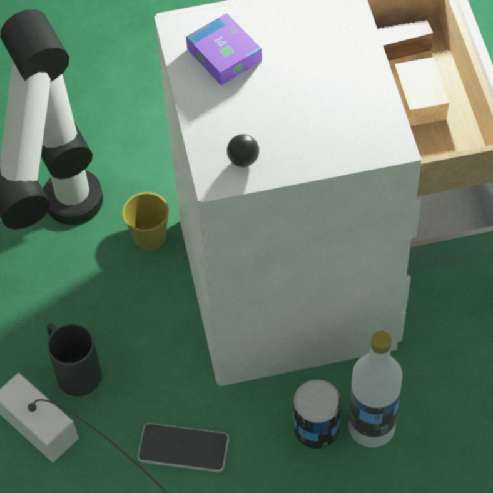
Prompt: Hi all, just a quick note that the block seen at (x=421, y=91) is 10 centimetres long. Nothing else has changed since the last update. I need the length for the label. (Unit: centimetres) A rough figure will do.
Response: 10 centimetres

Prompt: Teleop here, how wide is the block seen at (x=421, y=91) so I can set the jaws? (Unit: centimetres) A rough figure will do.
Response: roughly 7 centimetres

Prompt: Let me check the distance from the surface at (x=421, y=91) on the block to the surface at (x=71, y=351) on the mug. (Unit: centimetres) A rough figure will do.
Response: roughly 78 centimetres

